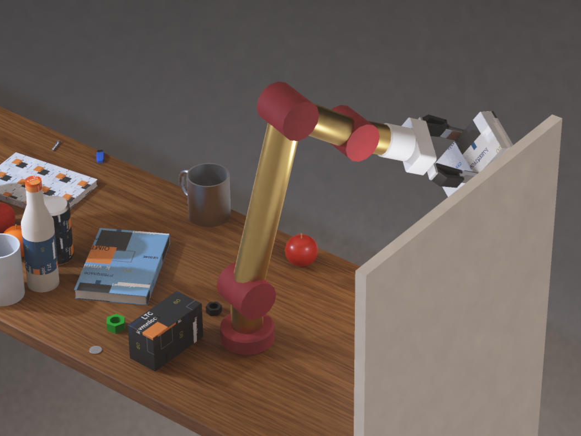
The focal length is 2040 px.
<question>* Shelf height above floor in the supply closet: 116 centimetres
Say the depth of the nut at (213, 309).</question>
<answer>374 centimetres</answer>
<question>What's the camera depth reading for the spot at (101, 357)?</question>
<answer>365 centimetres</answer>
